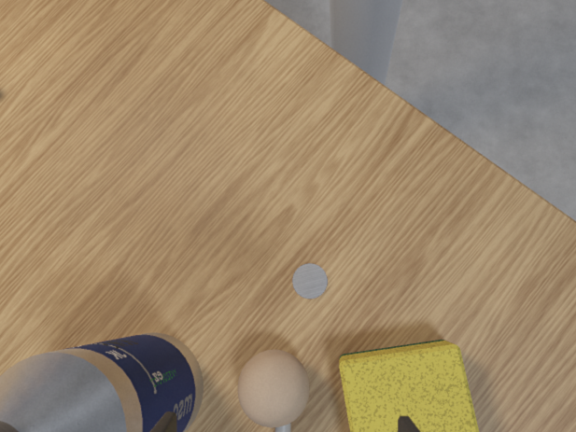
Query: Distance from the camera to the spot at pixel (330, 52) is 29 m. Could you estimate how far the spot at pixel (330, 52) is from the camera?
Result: About 29 cm, going by the photo. Is 29 m a typo?
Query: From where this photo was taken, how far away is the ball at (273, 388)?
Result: Close to 22 cm.
